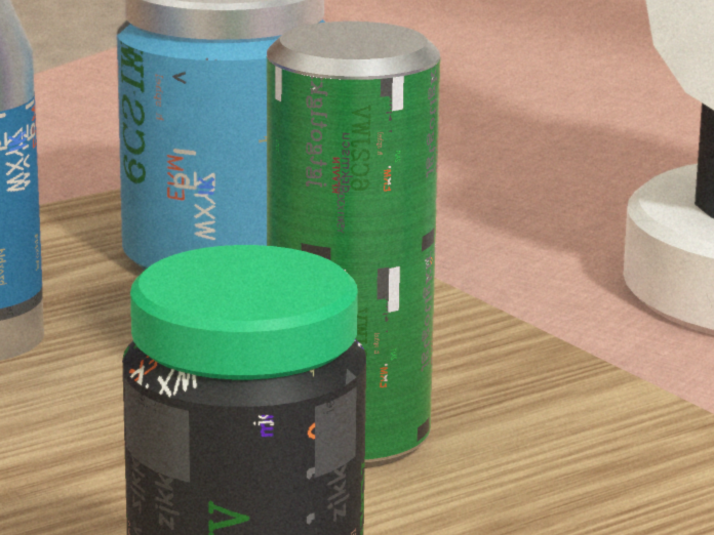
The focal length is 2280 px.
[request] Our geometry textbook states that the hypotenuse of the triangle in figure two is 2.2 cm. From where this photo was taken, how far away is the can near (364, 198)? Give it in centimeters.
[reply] 68.4 cm
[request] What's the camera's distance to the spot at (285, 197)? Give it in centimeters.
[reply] 69.3 cm
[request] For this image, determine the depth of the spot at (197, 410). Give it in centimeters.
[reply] 53.6 cm
